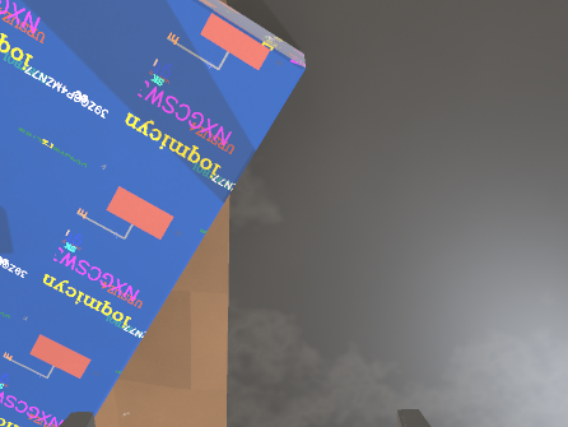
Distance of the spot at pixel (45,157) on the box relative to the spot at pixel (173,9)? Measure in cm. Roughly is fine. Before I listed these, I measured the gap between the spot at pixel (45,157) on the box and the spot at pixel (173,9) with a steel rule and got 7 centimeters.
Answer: Straight line: 7 centimeters.
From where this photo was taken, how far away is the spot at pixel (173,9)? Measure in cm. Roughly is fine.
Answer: Depth: 17 centimeters.
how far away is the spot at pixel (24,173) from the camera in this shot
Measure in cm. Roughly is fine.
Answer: 19 centimeters.
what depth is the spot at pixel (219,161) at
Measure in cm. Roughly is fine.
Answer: Depth: 18 centimeters.
